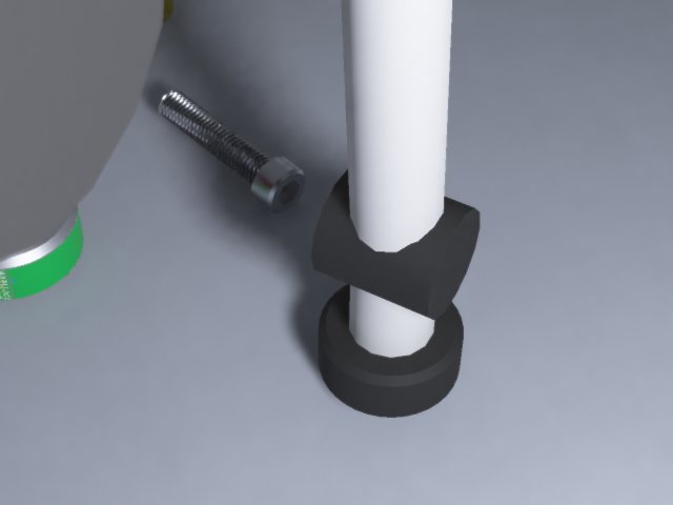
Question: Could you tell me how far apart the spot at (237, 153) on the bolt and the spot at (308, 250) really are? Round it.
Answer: ~8 centimeters

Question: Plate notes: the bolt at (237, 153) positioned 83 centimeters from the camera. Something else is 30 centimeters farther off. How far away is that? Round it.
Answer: 113 centimeters

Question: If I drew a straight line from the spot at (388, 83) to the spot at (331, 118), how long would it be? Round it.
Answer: ~33 centimeters

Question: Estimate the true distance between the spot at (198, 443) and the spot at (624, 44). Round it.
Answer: ~43 centimeters

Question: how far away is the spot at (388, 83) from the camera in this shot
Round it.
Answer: ~56 centimeters

